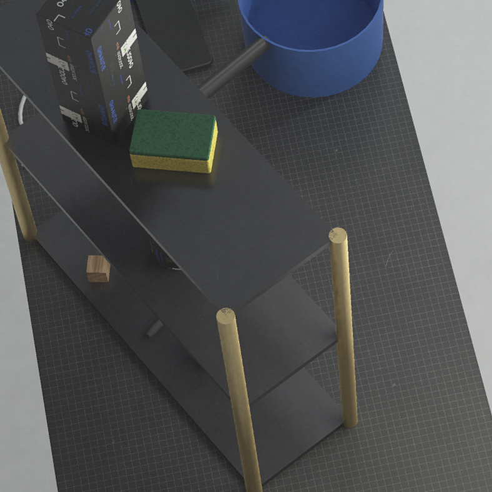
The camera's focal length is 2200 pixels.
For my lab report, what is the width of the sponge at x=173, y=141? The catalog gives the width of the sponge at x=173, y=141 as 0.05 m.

0.05 m

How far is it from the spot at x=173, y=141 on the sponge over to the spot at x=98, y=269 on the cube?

0.4 m

